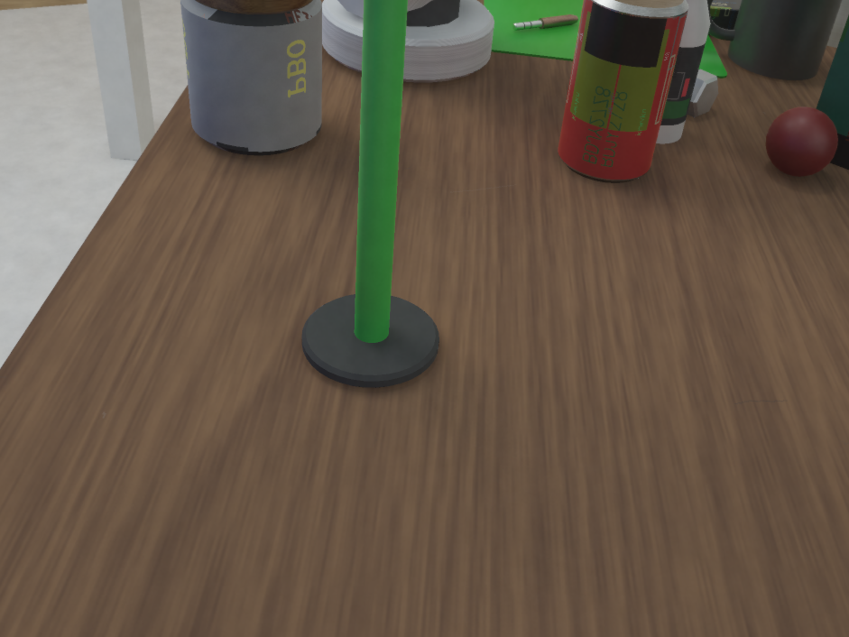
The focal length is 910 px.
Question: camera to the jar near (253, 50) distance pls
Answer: Roughly 54.2 centimeters.

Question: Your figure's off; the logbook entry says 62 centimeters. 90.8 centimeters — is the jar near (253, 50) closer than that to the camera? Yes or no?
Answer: Yes.

